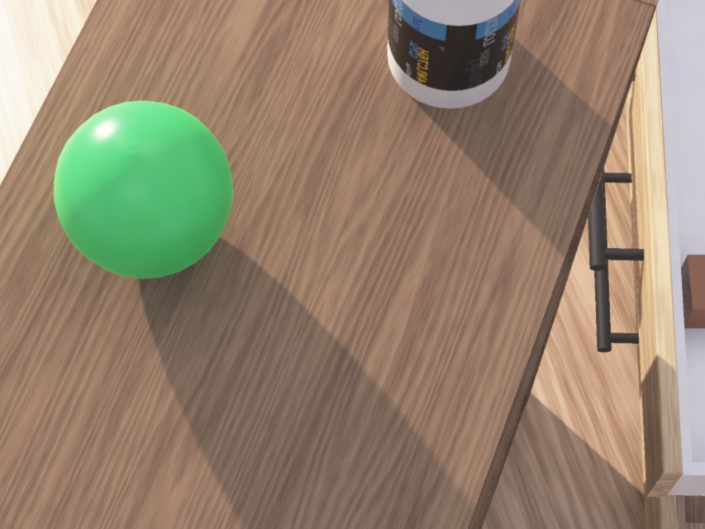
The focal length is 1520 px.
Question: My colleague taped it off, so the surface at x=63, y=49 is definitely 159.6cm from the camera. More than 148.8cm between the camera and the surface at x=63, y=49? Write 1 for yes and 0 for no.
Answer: 1

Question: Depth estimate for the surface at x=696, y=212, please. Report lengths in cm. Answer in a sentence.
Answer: The depth of the surface at x=696, y=212 is 127.2cm.

